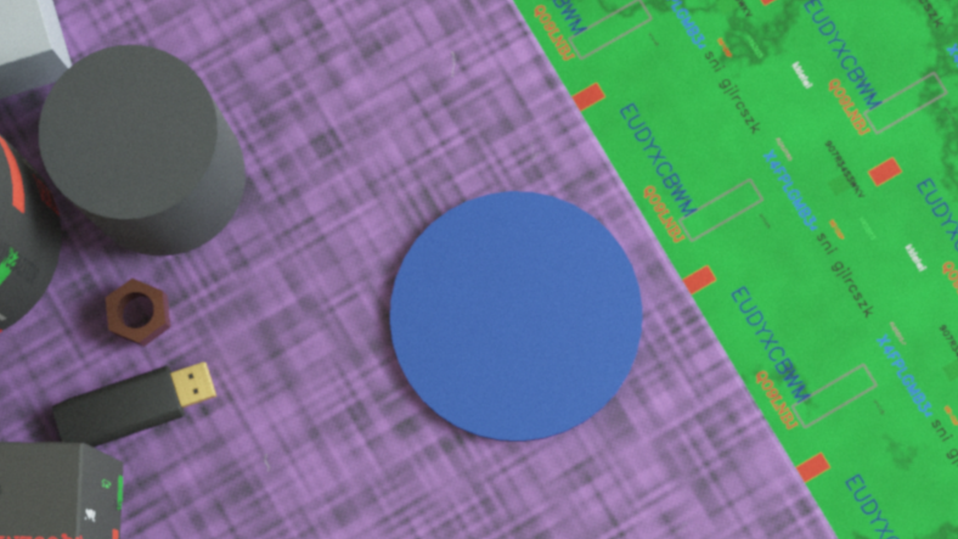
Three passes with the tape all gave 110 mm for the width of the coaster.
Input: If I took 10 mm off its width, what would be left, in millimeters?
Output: 100
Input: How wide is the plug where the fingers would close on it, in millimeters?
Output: 24
